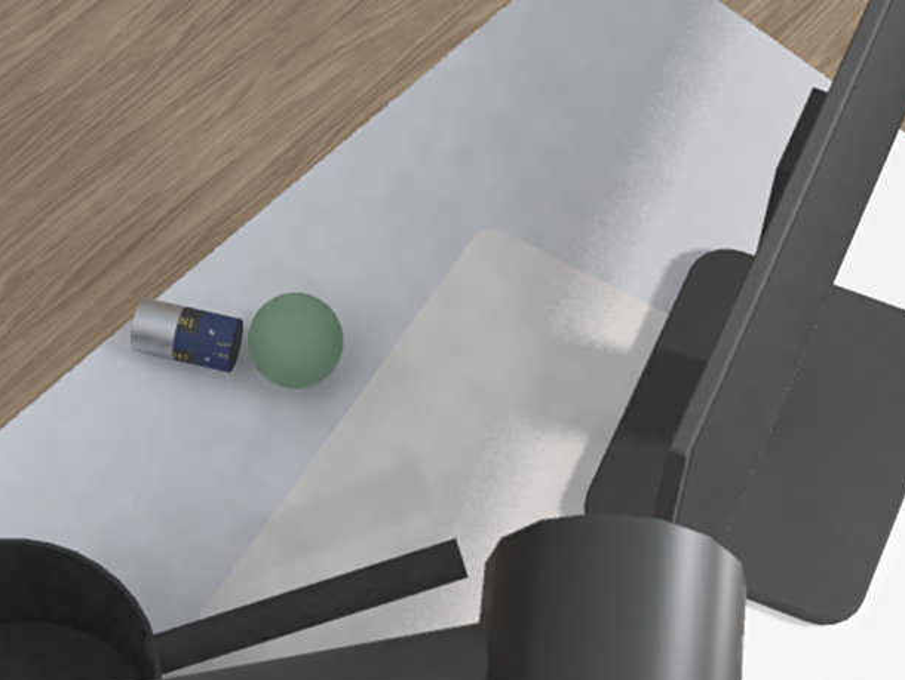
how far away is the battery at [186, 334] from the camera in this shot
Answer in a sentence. Seen from the camera, the battery at [186, 334] lies at a depth of 1.5 meters.
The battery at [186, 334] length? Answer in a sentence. The true length of the battery at [186, 334], not its pixel size, is 0.07 meters.
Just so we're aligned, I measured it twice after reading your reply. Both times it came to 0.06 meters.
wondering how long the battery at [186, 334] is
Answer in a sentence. The overall length of the battery at [186, 334] works out to 0.06 meters.
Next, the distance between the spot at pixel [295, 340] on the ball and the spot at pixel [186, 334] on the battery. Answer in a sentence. A string stretched from the spot at pixel [295, 340] on the ball to the spot at pixel [186, 334] on the battery would measure 0.07 meters.
